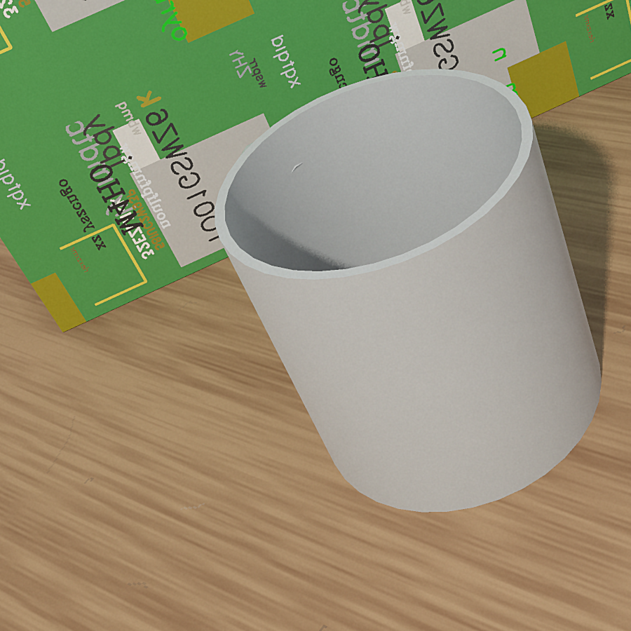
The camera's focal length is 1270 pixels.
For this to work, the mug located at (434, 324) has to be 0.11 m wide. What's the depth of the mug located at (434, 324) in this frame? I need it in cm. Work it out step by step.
Real size ≈ 8.7 cm
Endpoints: (272, 342), (566, 244)
Size in pixels = sqrt((566 - 272)^2 + (342 - 244)^2) = 310 px
Distance from the camera = focal length * real size / size in pixels = 1270 * 8.7 / 310 = 35.6 cm
